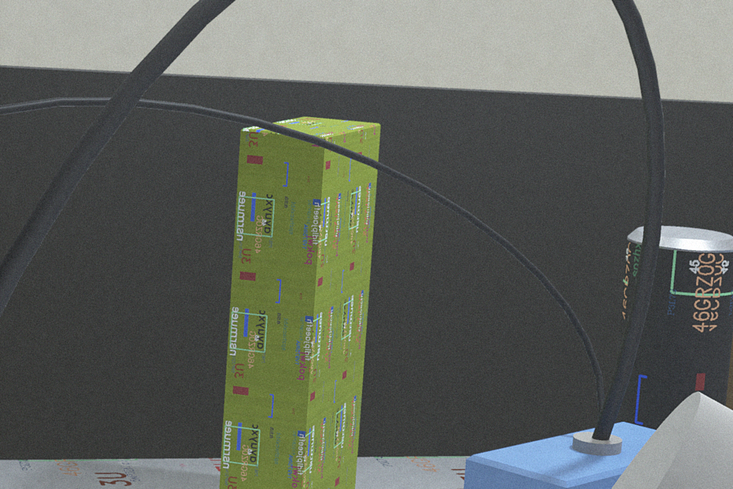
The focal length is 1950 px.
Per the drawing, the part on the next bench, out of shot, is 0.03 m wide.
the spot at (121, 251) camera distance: 1.31 m
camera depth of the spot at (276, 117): 1.32 m
